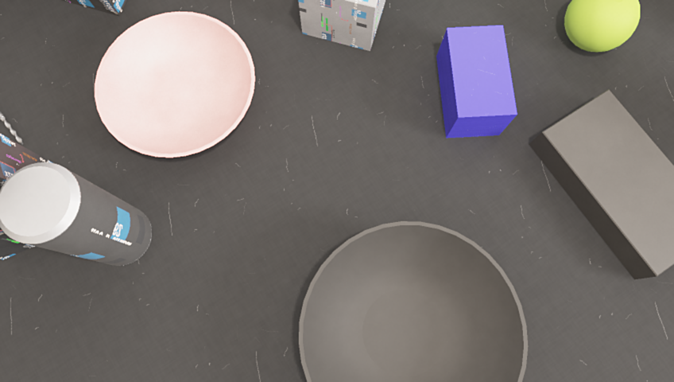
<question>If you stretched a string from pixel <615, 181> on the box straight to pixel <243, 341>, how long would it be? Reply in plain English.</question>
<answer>About 34.2 cm apart.</answer>
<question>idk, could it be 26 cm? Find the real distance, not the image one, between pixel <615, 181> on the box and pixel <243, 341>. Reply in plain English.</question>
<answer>Looks like 34.2 cm.</answer>
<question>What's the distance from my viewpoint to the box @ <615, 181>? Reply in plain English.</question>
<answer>Looks like 41.8 cm.</answer>
